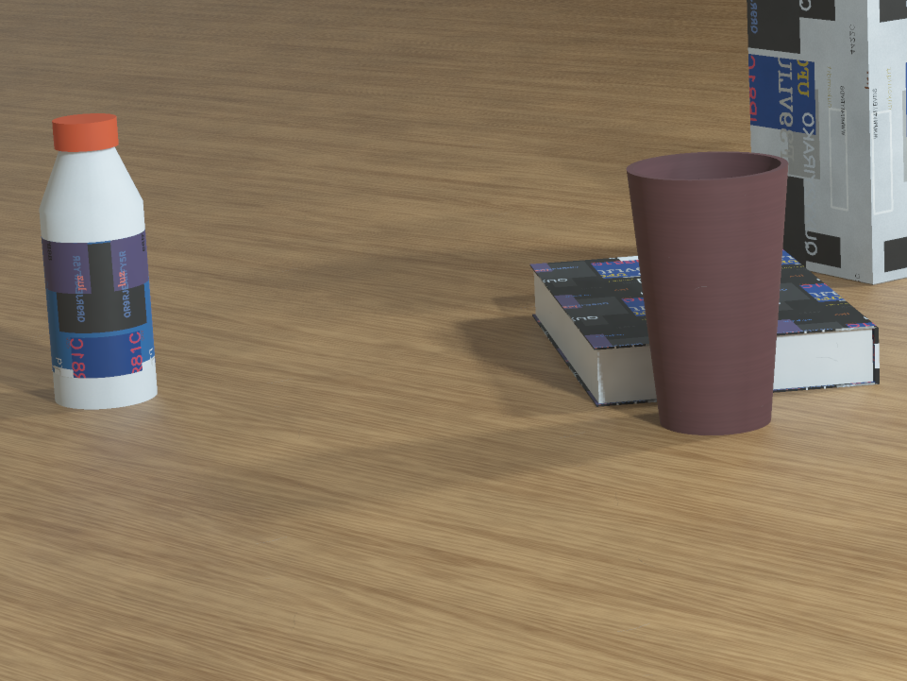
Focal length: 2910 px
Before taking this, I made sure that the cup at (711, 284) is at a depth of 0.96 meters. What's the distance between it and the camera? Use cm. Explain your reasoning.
Depth = 96.0 cm (as stated)
There's nothing to calculate: the depth is 96.0 cm.
